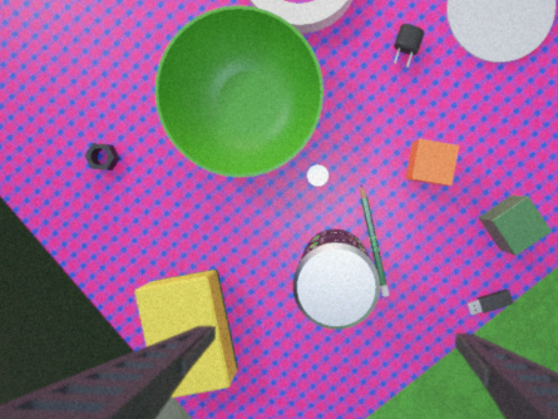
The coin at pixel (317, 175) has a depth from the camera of 44cm.
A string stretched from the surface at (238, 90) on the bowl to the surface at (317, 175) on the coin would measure 11cm.
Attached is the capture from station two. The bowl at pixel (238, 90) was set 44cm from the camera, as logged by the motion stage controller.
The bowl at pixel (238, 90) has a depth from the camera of 44cm.
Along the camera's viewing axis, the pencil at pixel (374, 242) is 43cm out.
